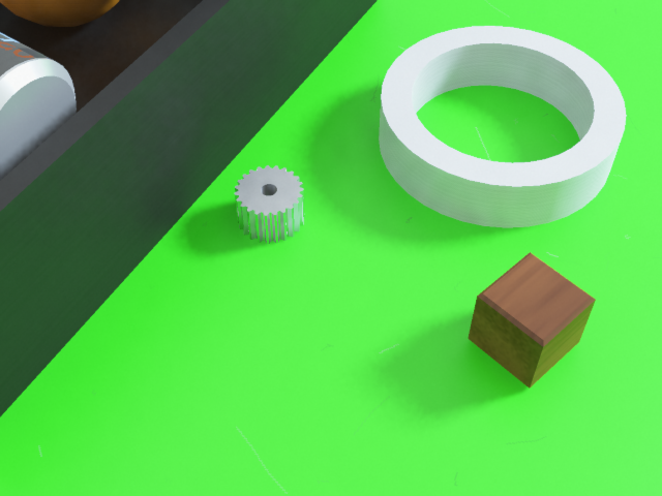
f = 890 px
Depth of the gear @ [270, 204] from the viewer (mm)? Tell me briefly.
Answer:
That's 342 mm.
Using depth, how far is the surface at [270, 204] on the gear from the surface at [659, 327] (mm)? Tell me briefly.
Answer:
~152 mm
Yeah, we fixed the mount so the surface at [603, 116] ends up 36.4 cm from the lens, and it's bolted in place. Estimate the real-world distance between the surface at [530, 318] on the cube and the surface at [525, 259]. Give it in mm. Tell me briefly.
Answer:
It comes to 25 mm.
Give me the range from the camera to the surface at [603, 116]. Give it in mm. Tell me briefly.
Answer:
From what you told me, 364 mm.
